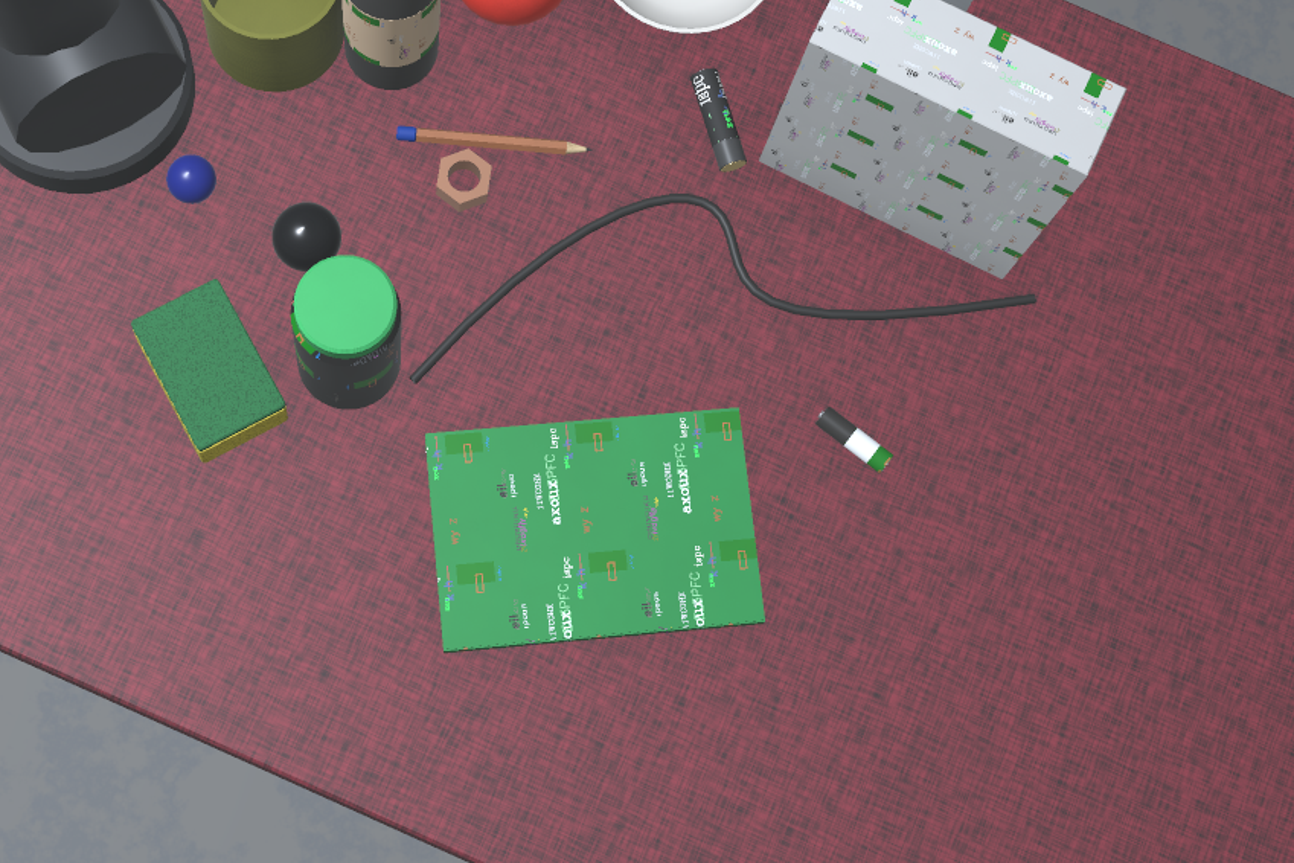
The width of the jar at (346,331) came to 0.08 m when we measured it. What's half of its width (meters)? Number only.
0.04

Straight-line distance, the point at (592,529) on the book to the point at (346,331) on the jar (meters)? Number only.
0.28

